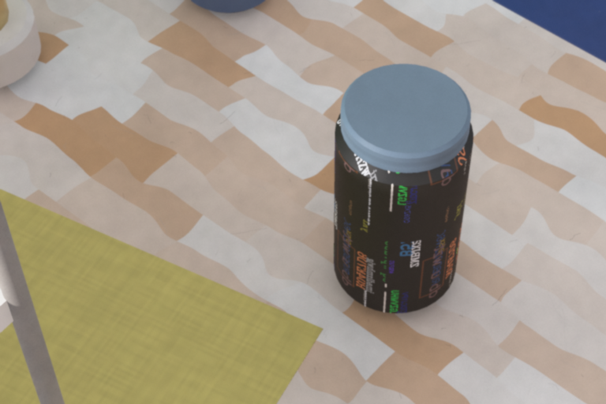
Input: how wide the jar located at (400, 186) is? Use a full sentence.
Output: The jar located at (400, 186) has a width of 71 mm.
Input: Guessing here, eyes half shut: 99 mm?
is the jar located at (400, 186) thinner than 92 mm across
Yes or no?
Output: Yes.
